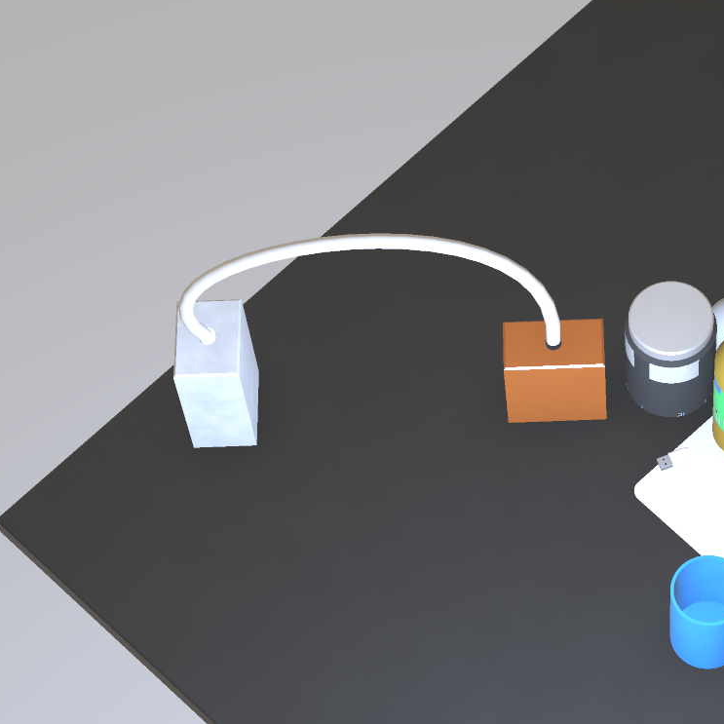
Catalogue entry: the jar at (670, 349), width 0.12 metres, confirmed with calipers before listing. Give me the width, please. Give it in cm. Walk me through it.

True span = 12.0 cm, as given
Answer: 12.0 cm
